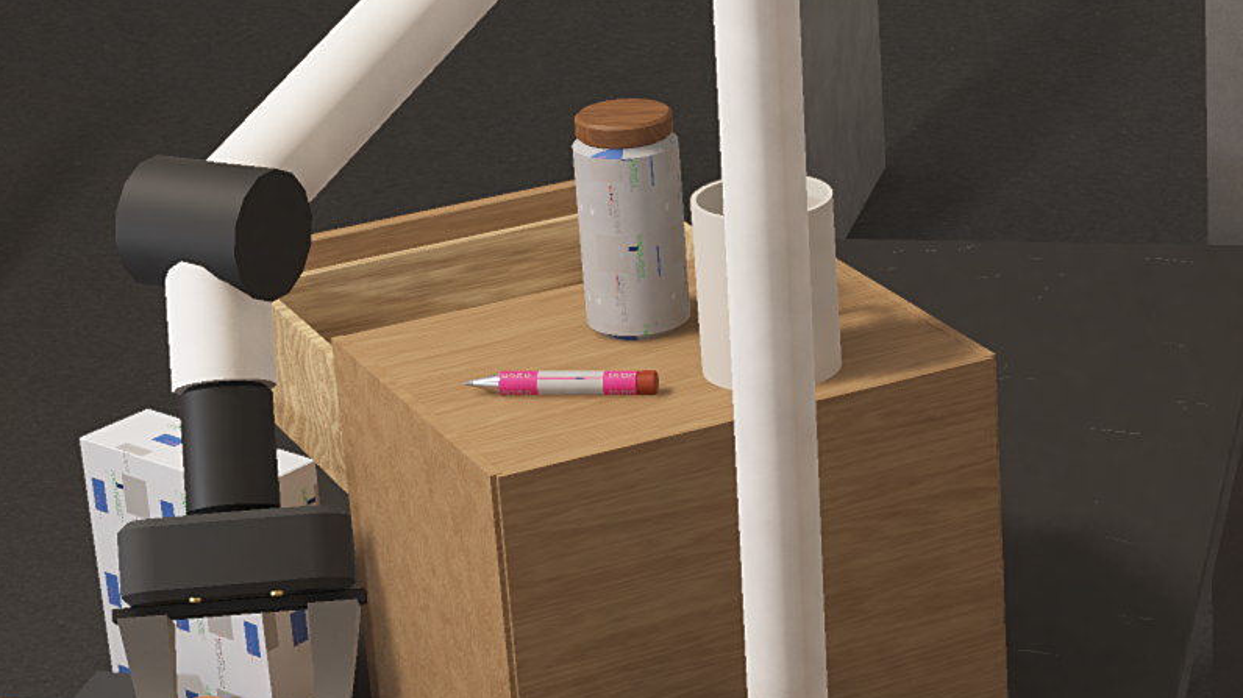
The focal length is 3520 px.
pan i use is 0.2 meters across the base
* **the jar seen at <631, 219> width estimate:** 0.06 meters.
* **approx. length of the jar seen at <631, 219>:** 0.15 meters.
